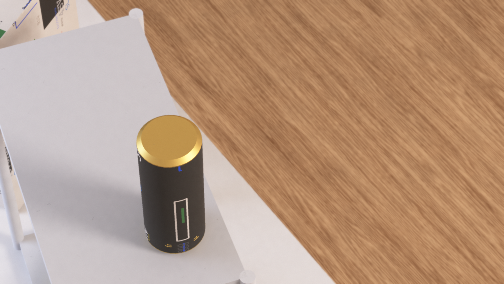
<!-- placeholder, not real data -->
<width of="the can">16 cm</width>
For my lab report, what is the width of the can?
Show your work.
Distance ≈ 119.5 cm
Edges: (140, 186), (203, 182)
Apparent span = √((203 − 140)² + (186 − 182)²) = 63 px
Focal length ≈ 1450 px
True span = distance × apparent span / focal length = 119.5 × 63 / 1450 = 5.2 cm
